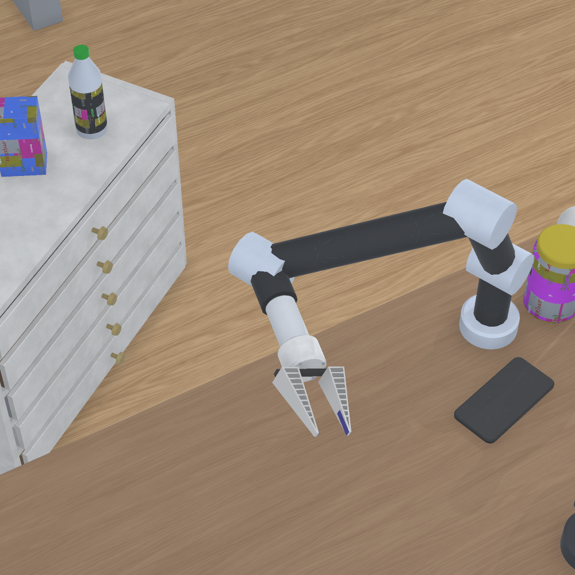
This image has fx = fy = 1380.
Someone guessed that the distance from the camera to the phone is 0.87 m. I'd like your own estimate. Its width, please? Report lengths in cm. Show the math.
Depth ≈ 197.4 cm
Edges: (487, 381), (521, 417)
Span in the image = √((521 - 487)² + (417 - 381)²) = 50 px
True span = depth · span in the image / focal length = 197.4 · 50 / 1380 = 7.2 cm
